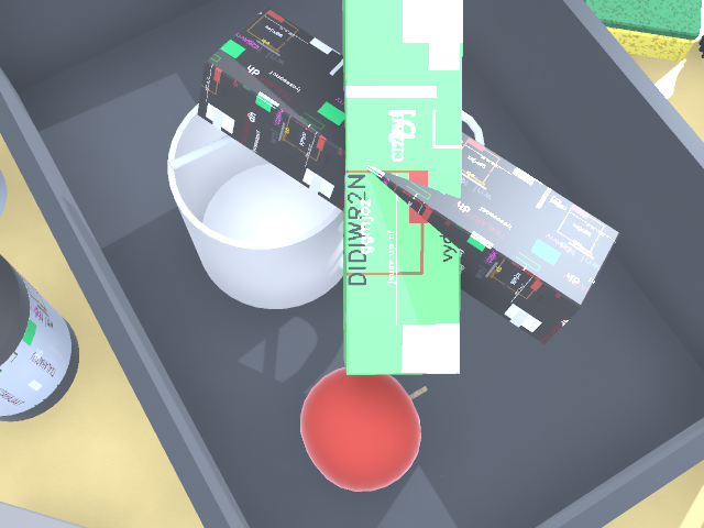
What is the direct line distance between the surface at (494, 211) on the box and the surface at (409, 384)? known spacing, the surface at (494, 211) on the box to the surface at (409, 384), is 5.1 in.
5.1 in.

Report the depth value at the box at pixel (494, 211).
14.2 in.

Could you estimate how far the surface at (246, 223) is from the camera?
19.1 in.

